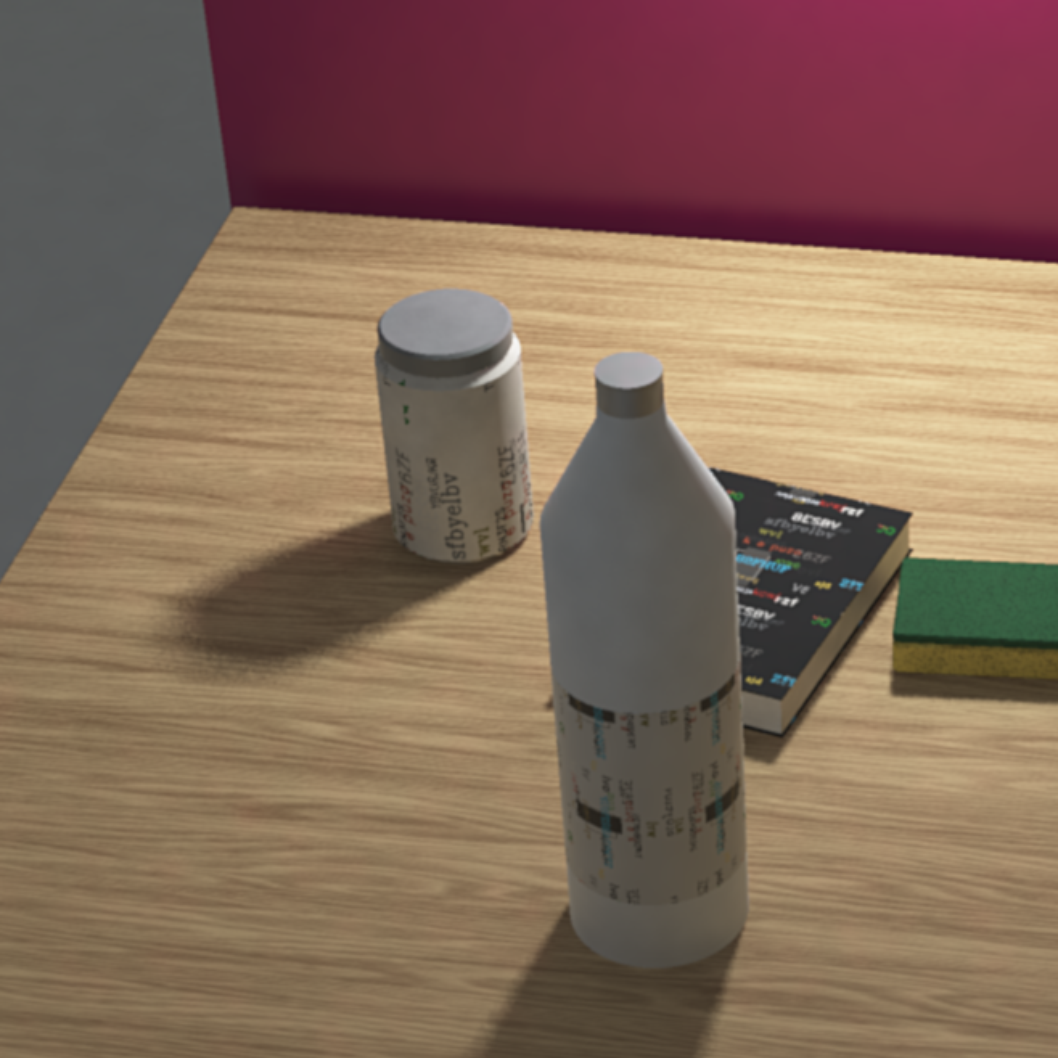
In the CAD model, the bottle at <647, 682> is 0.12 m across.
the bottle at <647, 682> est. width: 0.12 m.
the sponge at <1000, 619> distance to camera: 2.47 m.
